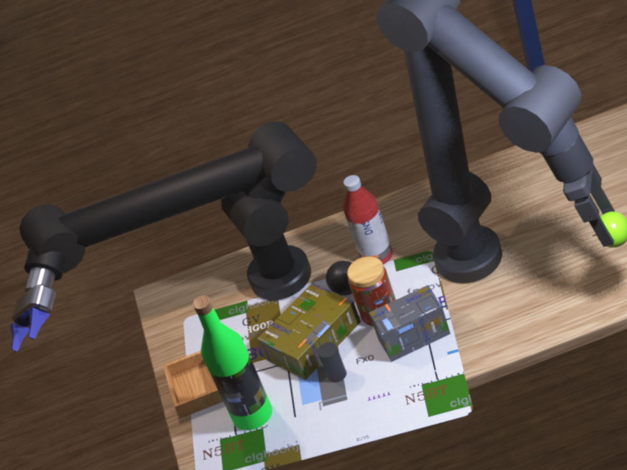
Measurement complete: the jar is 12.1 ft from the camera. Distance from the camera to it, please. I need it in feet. 12.1
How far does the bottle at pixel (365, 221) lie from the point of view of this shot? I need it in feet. 12.5
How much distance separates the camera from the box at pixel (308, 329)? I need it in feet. 12.2
